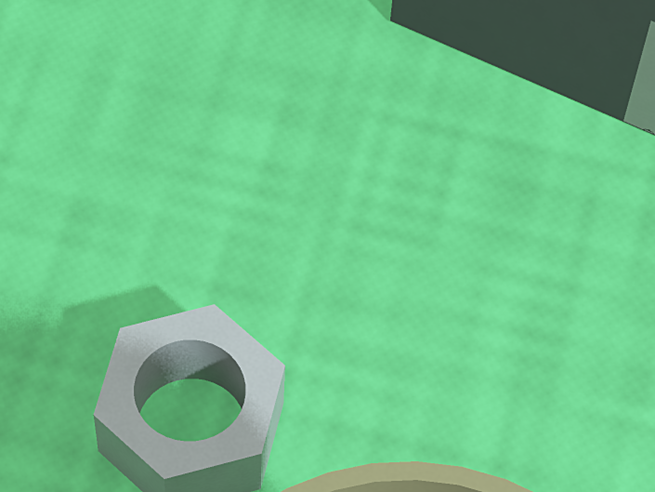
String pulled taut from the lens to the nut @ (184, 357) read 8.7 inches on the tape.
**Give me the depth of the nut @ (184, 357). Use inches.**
8.7 inches

